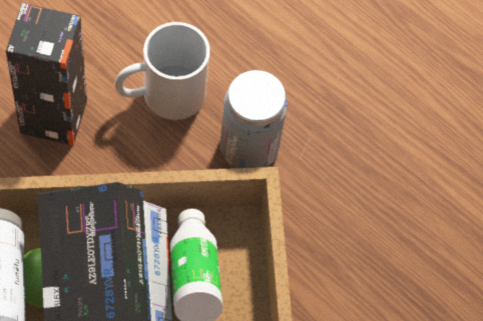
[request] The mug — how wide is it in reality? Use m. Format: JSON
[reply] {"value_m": 0.08}
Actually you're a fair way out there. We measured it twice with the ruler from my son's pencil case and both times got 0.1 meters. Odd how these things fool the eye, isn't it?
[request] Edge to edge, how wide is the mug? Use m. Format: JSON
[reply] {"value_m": 0.1}
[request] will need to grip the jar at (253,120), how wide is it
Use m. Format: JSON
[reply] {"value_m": 0.08}
